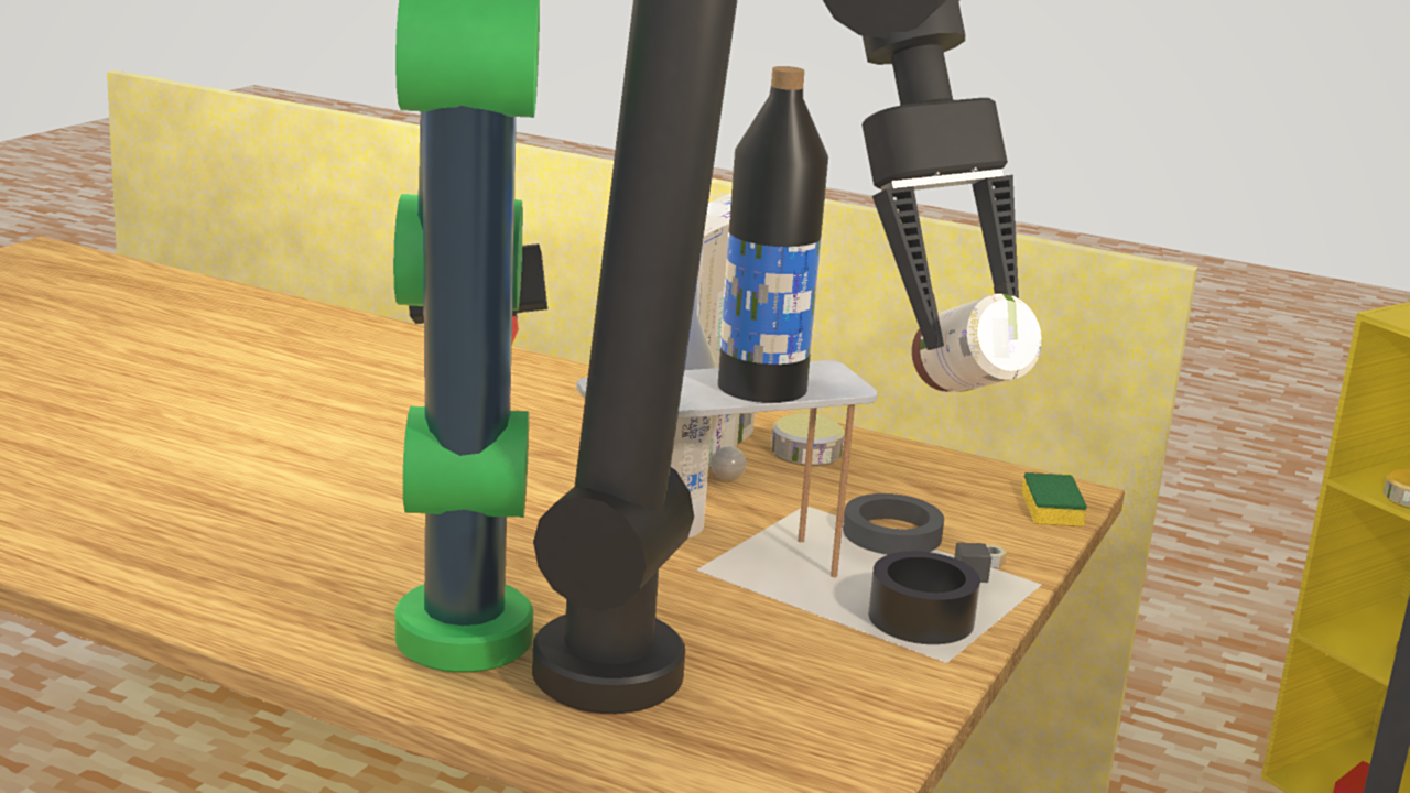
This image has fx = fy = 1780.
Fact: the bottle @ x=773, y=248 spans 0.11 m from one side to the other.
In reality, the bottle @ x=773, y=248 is 0.11 m wide.
